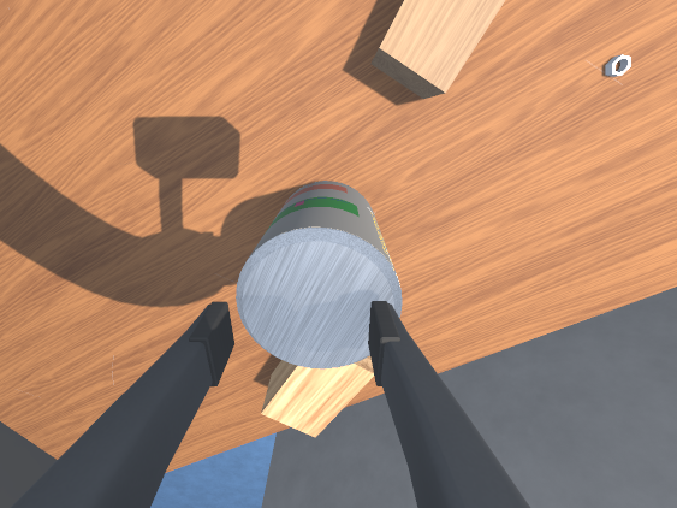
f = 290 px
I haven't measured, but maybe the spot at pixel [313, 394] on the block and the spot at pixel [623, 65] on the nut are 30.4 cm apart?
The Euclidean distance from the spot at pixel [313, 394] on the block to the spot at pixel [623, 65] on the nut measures 30.1 cm.
